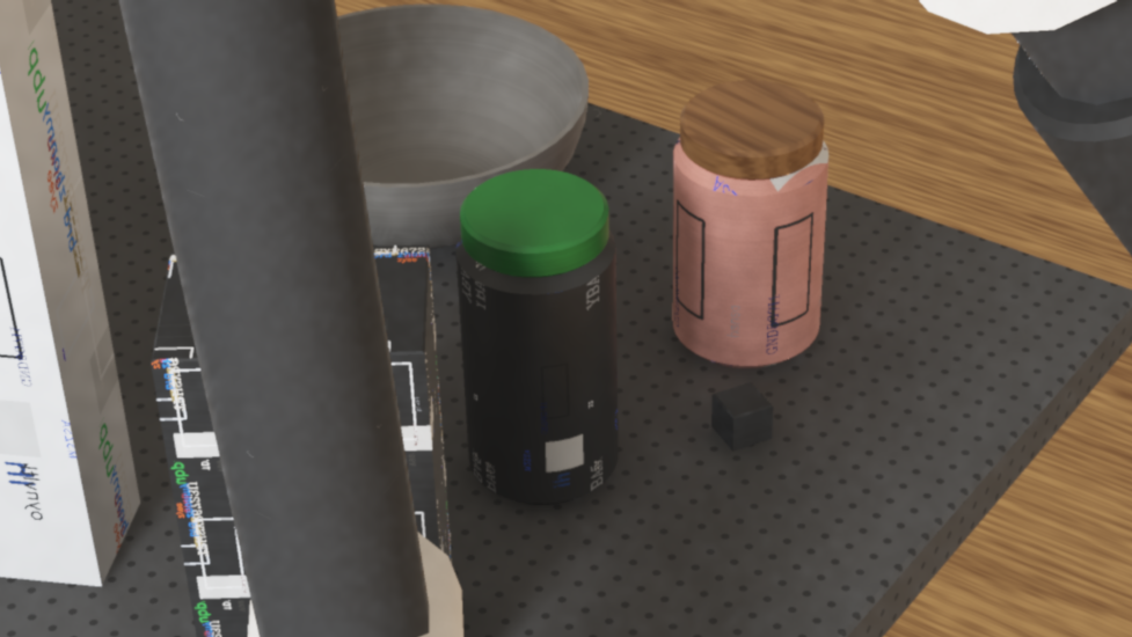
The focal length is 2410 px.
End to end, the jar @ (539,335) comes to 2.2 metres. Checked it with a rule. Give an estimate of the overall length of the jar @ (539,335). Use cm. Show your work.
2.2 metres can't be right, so I'll go by the picture.
Distance ≈ 100.8 cm
Edge pixels: (530, 169), (551, 504)
Span in pixels = √((551 − 530)² + (504 − 169)²) = 336 px
Actual span = distance × span in pixels ÷ focal length = 100.8 × 336 ÷ 2410 = 14.1 cm
